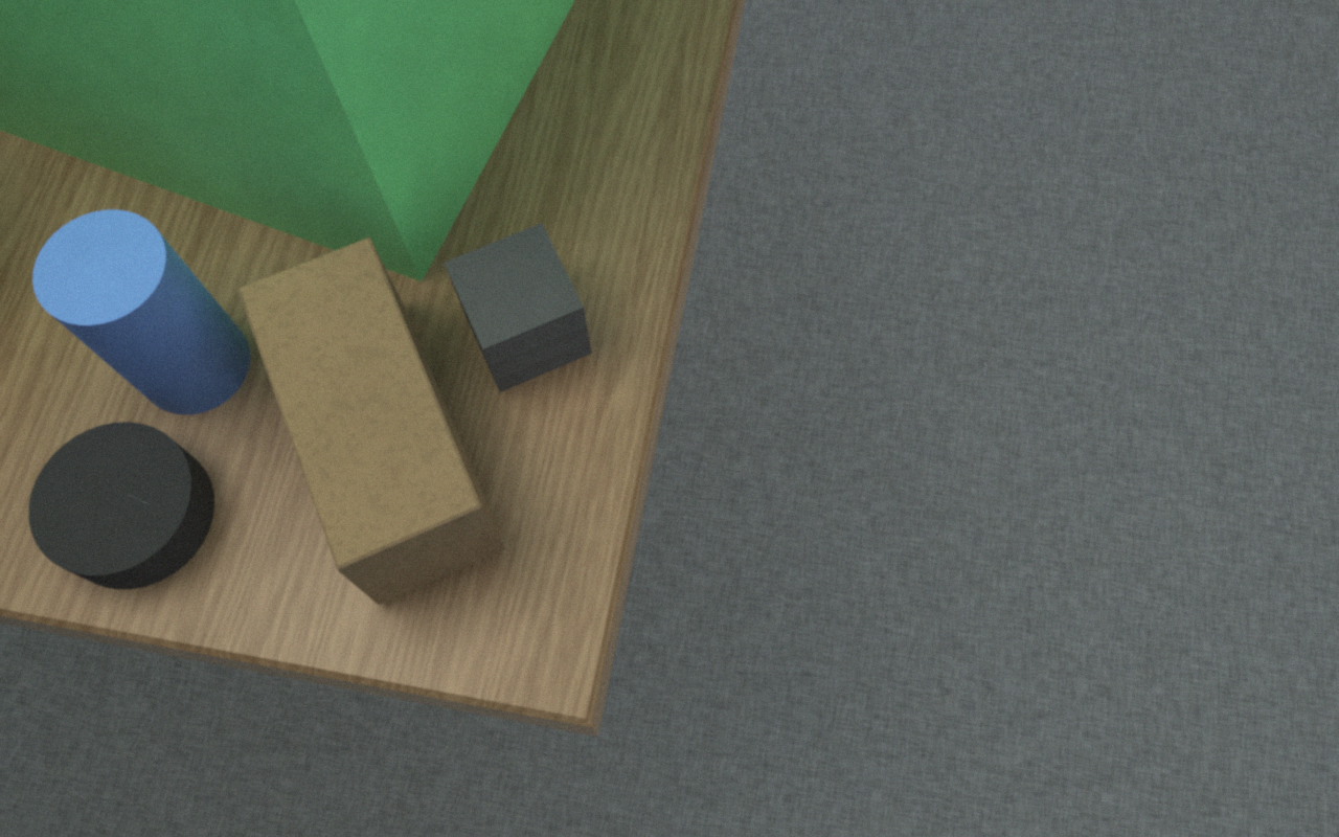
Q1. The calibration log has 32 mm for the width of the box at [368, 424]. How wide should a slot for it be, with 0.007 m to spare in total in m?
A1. 0.039 m

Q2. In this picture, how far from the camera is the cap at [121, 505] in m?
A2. 0.248 m

